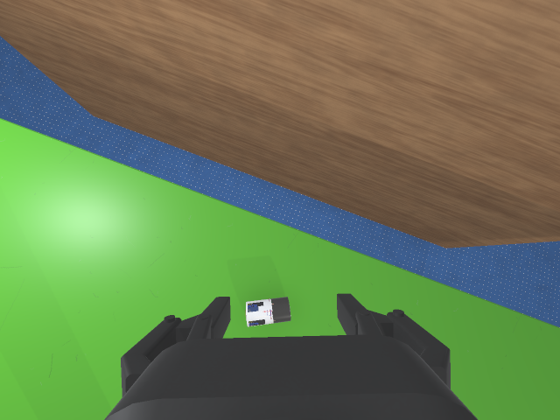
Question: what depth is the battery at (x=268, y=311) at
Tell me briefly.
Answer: Roughly 341 mm.

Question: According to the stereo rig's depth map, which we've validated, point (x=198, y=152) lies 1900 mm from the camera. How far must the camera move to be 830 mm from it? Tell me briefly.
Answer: It works out to 1070 mm.

